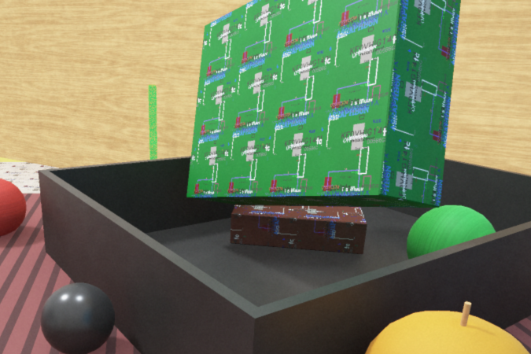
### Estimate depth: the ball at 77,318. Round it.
28 centimetres.

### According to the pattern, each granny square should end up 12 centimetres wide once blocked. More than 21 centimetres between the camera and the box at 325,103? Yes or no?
Yes.

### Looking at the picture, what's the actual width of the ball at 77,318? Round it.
4 centimetres.

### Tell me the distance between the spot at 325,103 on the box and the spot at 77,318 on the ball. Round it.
20 centimetres.

